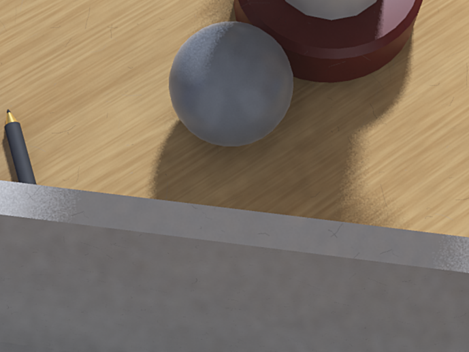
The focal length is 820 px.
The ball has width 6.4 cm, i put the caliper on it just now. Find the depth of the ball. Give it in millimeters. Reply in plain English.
The depth is 406 millimeters.
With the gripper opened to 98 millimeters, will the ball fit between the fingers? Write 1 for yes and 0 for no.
1
